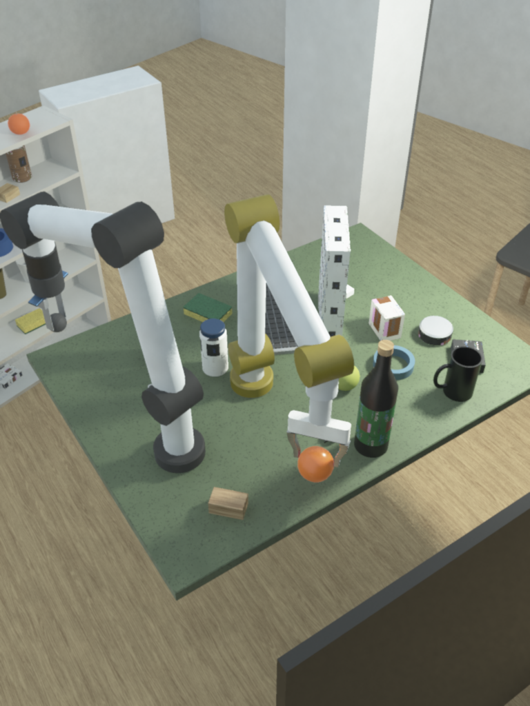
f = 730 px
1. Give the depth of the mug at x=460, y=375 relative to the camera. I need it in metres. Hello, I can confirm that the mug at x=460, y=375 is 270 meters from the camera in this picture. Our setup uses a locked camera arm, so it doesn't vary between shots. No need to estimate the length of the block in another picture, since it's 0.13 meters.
270 meters can't be right. It looks like about 1.67 meters.
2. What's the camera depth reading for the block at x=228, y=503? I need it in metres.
1.48 meters
